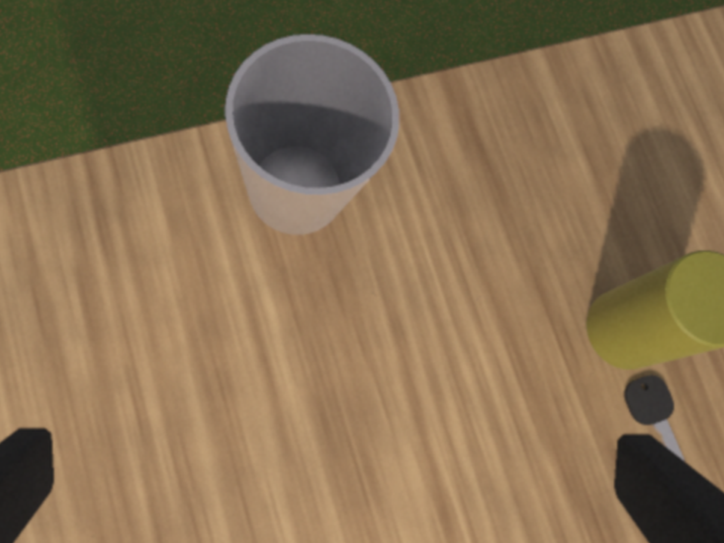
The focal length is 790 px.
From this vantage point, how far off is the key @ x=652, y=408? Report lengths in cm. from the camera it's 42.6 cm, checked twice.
42.6 cm
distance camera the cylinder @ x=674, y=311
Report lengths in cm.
35.2 cm
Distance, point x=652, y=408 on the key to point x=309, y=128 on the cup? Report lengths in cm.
23.5 cm
